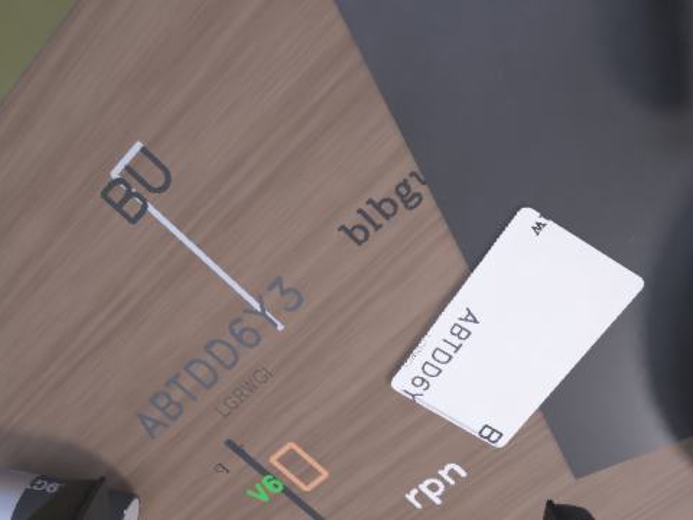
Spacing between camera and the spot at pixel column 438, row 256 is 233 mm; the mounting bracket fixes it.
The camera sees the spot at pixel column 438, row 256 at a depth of 233 mm.
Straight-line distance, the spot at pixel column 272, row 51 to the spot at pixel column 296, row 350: 123 mm.
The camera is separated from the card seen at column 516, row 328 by 241 mm.
